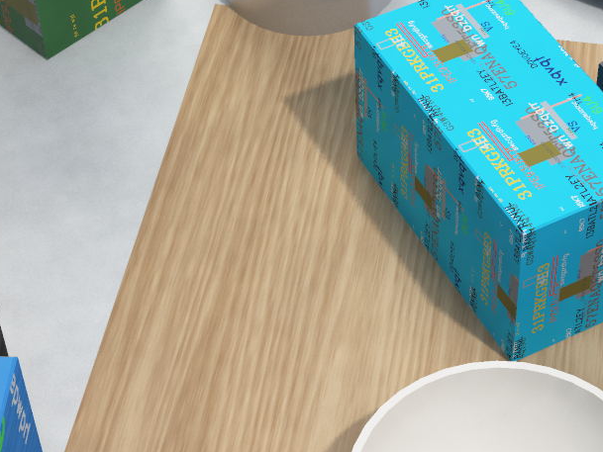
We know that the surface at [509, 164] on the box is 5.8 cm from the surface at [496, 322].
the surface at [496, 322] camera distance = 57.2 cm
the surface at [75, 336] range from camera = 58.8 cm
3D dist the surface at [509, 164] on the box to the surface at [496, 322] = 5.8 cm
